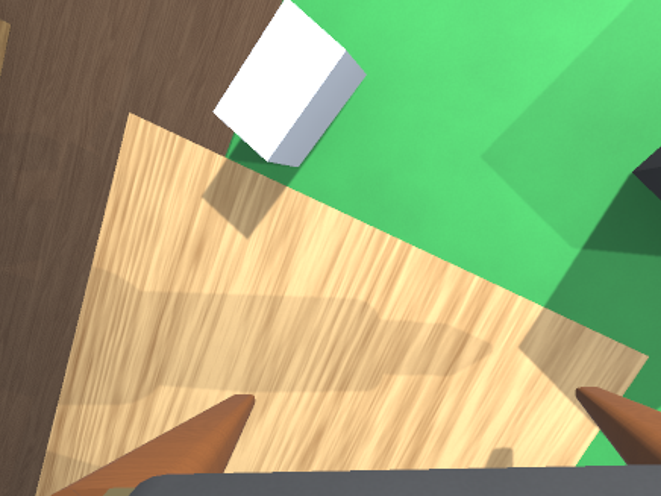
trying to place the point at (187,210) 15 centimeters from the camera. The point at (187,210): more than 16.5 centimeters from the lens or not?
yes

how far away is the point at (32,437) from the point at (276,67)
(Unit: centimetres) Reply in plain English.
My estimate is 144.5 centimeters.

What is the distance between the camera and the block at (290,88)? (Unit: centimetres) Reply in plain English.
14.7 centimeters.

